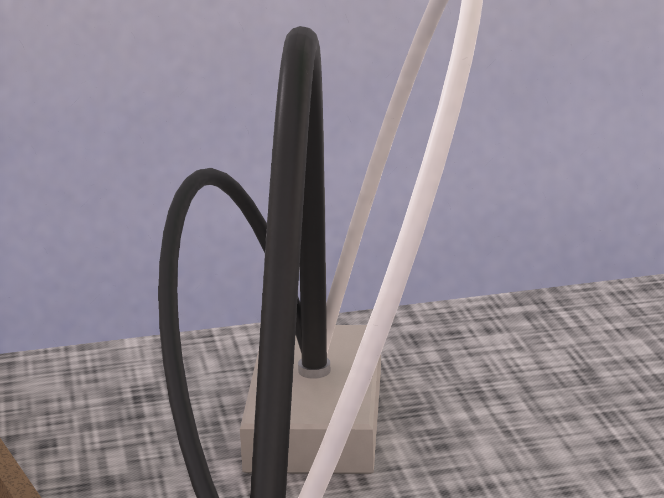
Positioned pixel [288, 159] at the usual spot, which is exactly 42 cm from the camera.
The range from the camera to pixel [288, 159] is 42 cm.
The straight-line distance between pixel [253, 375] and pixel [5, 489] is 15.7 cm.
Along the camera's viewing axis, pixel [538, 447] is 58.1 cm out.
